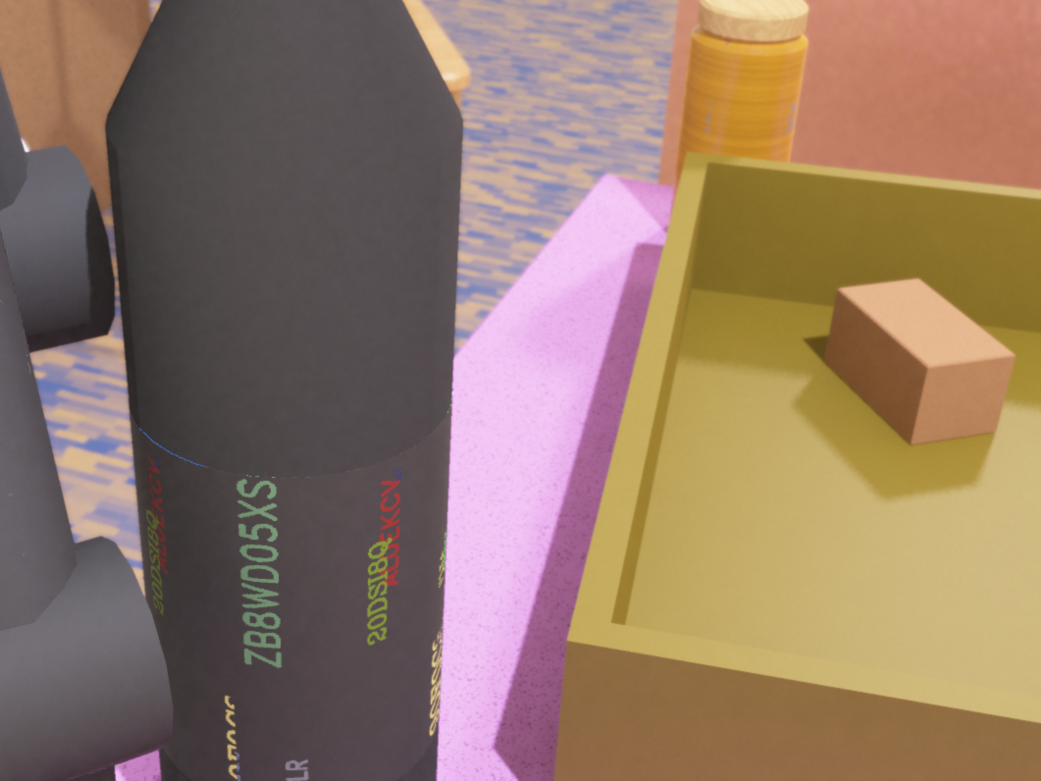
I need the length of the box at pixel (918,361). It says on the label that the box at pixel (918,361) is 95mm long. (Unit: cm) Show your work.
Actual size = 9.5 cm (your figure)
Answer: 9.5 cm
